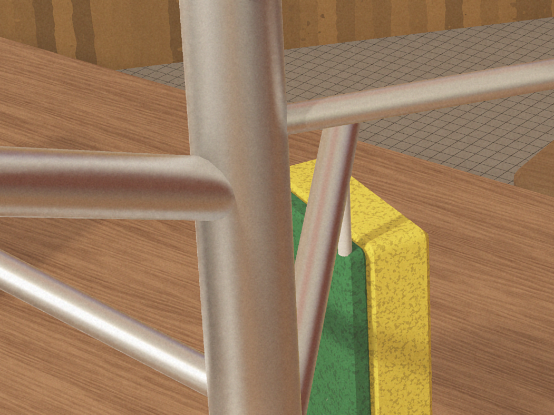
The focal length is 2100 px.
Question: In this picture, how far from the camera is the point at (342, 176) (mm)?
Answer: About 519 mm.

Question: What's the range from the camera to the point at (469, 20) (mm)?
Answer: About 3346 mm.

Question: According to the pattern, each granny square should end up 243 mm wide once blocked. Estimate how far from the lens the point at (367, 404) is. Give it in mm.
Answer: About 572 mm.

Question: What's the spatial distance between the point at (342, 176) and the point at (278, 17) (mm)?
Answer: About 133 mm.

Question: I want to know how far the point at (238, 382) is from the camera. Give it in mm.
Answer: About 419 mm.

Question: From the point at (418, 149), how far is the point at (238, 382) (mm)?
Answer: About 2548 mm.

